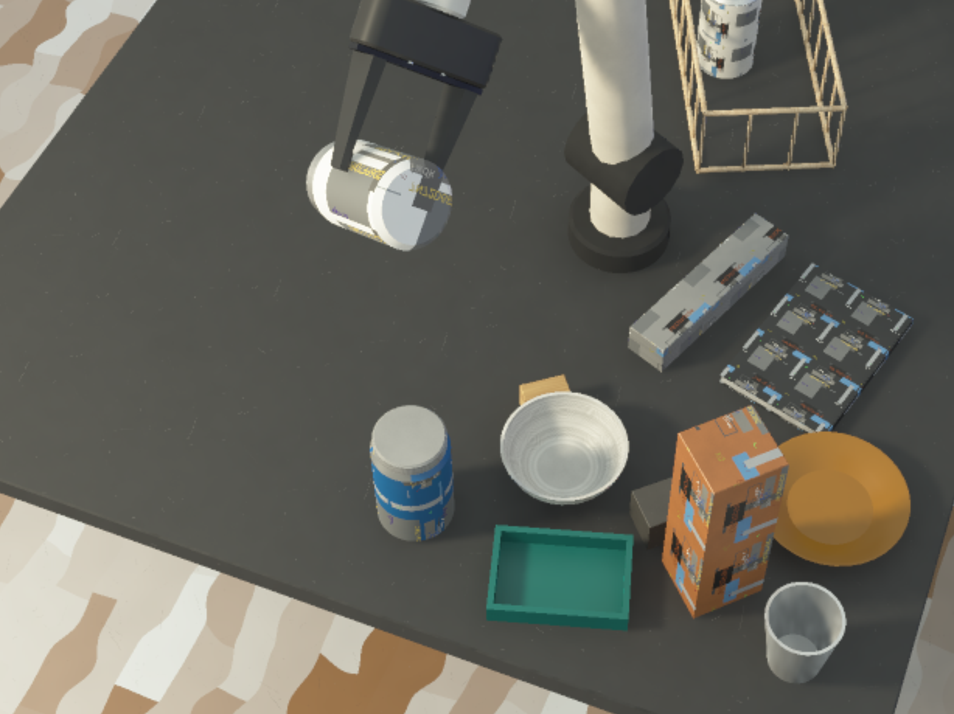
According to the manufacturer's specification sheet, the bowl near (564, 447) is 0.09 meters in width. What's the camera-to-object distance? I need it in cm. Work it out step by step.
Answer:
Real size ~ 9.0 cm, as given
Opposite edges: (522, 405), (605, 488)
Size in pixels = sqrt((605 - 522)**2 + (488 - 405)**2) = 117 px
Focal length ~ 1800 px
Distance = focal length * real size / size in pixels = 1800 * 9.0 / 117 = 138.5 cm
